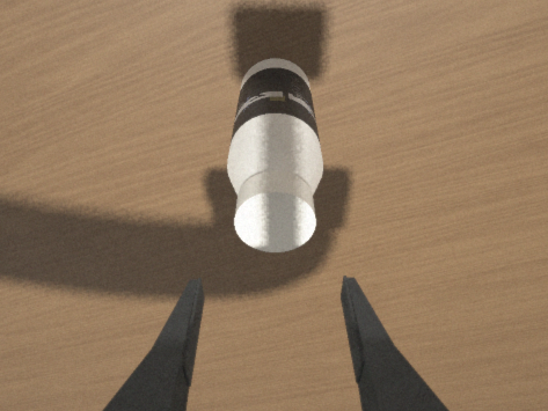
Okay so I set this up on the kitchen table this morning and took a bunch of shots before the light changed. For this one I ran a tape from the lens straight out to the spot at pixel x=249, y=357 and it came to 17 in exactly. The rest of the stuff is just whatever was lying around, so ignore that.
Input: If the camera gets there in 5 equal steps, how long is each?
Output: 3.4 in
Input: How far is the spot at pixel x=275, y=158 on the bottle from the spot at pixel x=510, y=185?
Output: 8.5 in
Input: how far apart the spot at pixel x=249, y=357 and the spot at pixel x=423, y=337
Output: 7.3 in
